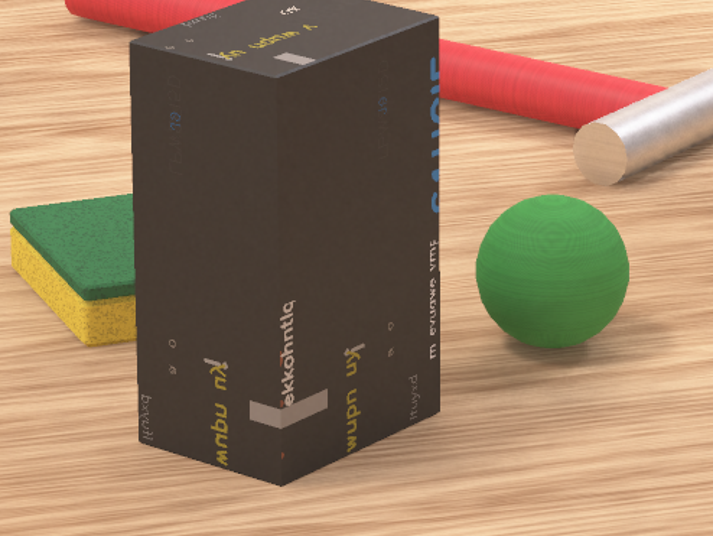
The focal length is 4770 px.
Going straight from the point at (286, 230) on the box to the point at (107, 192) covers 0.33m.
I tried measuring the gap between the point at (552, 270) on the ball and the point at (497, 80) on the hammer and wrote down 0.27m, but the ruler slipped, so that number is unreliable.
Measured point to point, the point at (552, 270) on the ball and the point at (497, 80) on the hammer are 0.29m apart.
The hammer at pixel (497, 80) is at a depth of 2.01m.
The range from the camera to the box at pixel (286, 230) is 1.61m.
